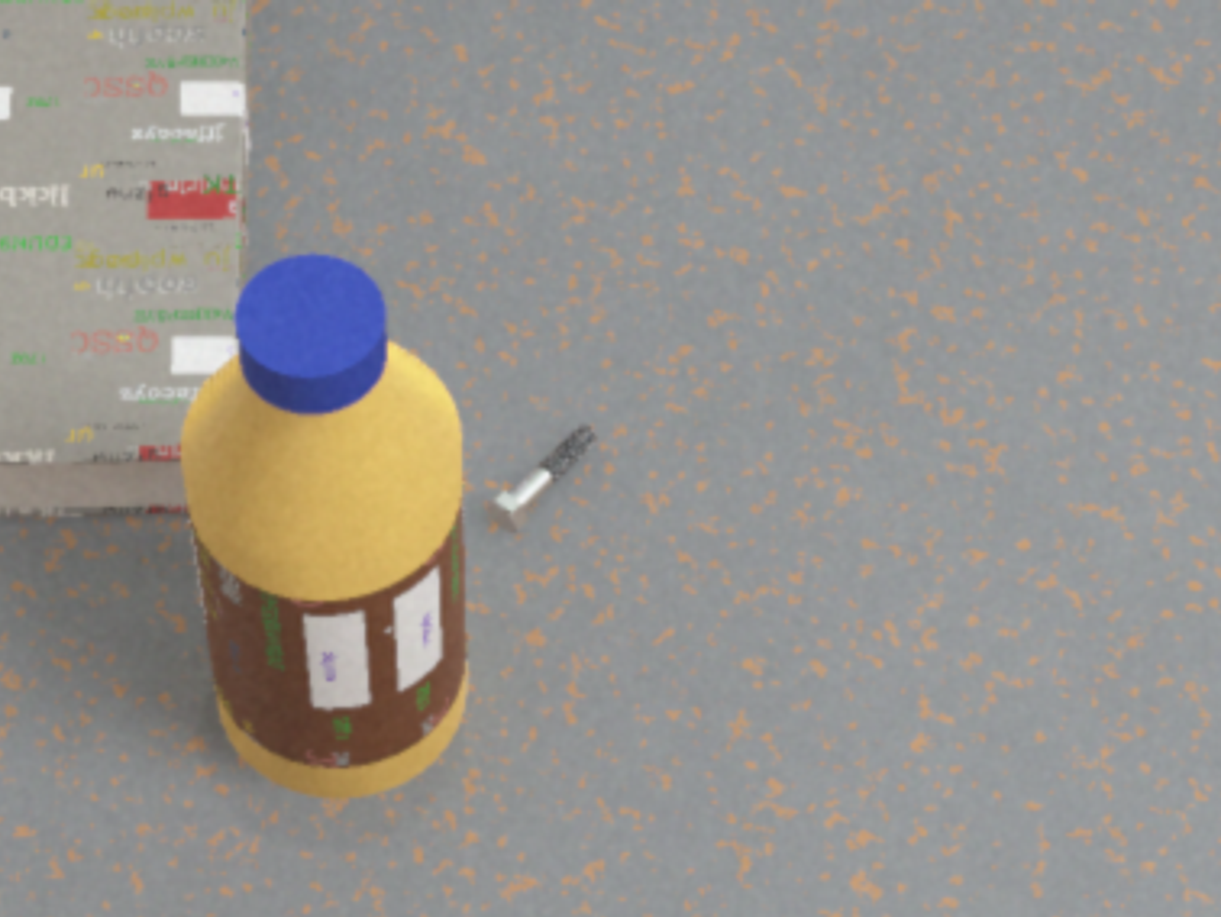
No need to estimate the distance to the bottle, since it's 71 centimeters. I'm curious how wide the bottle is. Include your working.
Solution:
Distance ≈ 71.0 cm (given)
Opposite edges: (191, 531), (462, 520)
Apparent size = √((462 - 191)² + (531 - 520)²) = 271 px
Focal length ≈ 3340 px
Physical size = distance · apparent size / focal length = 71.0 · 271 / 3340 = 5.8 cm
